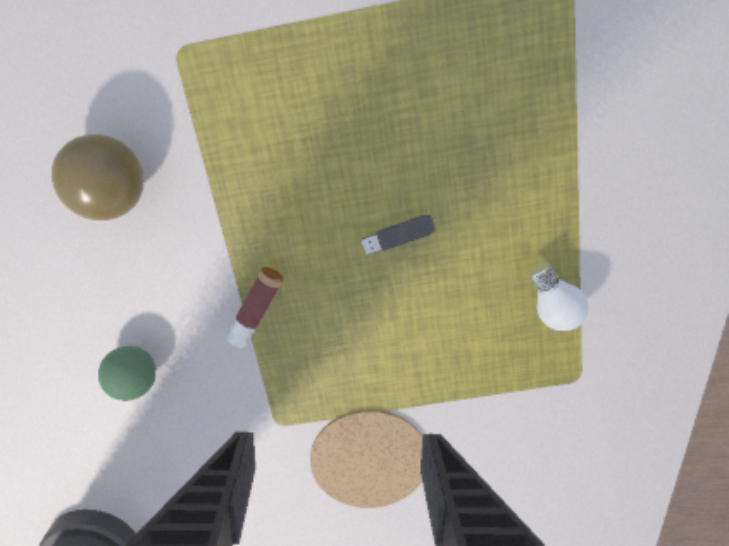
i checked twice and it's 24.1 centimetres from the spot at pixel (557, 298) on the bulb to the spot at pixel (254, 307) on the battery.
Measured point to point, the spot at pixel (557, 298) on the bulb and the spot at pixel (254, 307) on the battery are 24.1 centimetres apart.
